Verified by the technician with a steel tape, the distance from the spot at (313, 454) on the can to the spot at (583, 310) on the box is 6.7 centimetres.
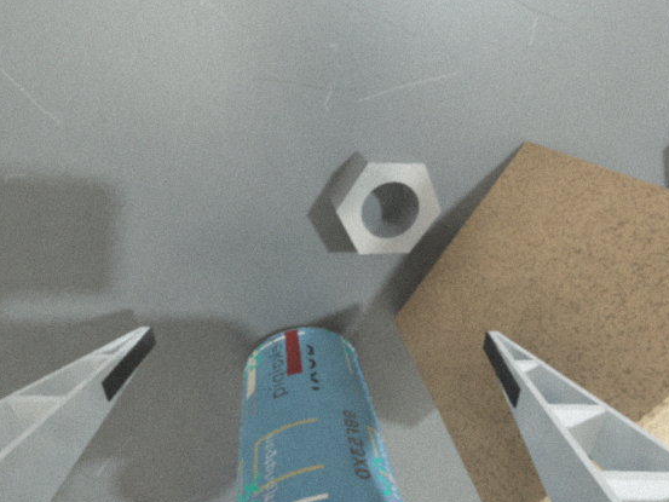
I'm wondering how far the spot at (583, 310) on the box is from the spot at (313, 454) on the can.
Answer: 6.7 centimetres
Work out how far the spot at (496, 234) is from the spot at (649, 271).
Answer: around 4 centimetres
